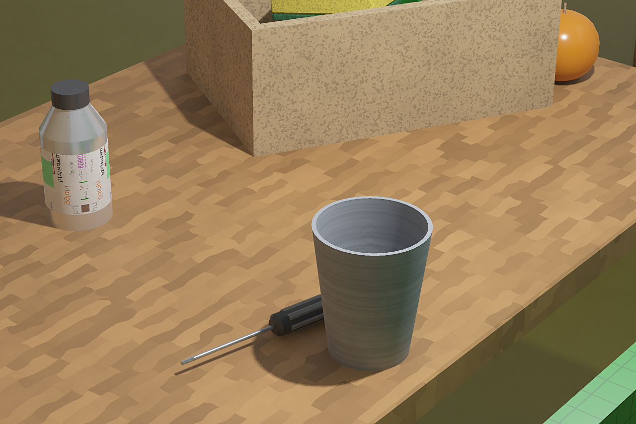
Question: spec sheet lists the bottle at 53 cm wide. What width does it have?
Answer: I think there's been a mix-up: it looks like 53 mm, not 53 cm.

